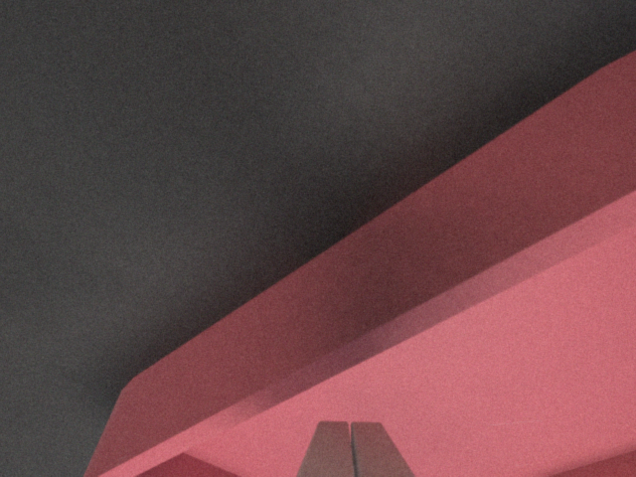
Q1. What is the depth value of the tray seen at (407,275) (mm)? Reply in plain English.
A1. 60 millimeters from the camera.

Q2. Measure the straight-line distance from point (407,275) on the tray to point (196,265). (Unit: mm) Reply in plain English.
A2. Around 50 millimeters.

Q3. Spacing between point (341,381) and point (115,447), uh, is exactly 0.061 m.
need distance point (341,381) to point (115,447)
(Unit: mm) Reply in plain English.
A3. 61 millimeters

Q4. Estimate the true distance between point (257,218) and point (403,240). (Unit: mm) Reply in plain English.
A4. Straight line: 31 millimeters.

